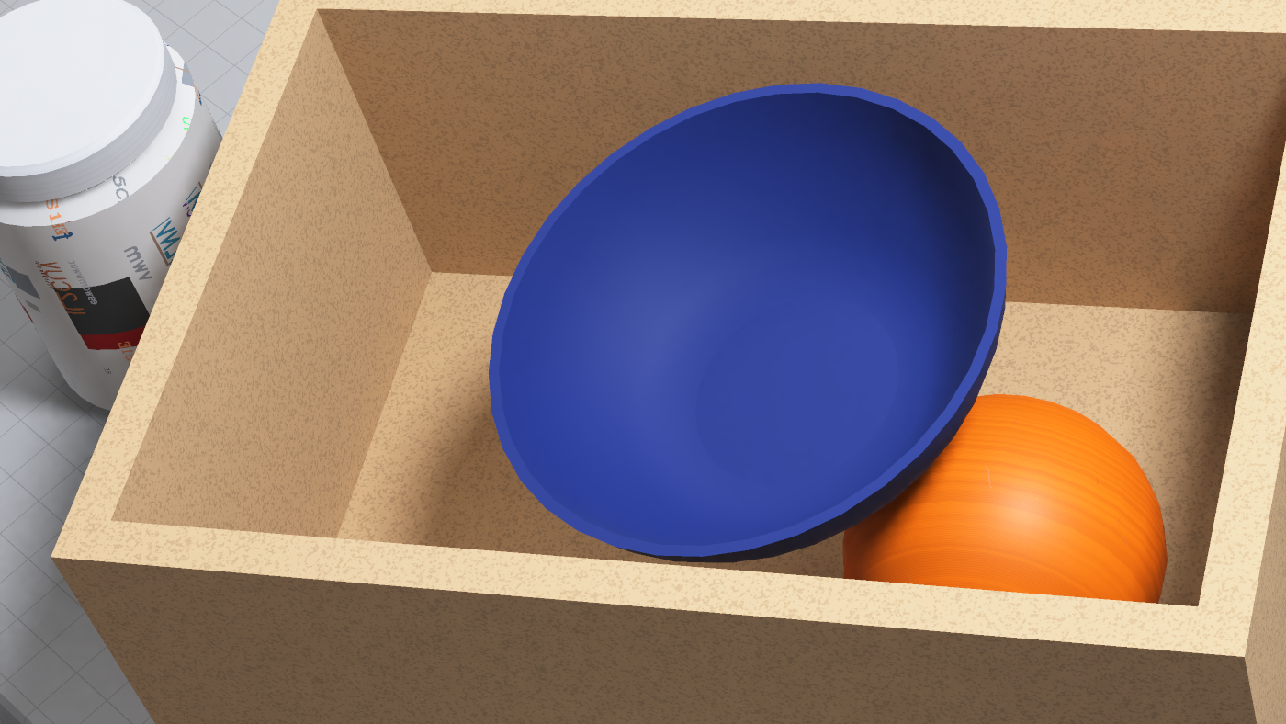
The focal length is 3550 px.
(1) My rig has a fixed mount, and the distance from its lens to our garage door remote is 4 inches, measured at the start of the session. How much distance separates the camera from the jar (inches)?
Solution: 39.1 inches.
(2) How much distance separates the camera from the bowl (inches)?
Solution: 37 inches.
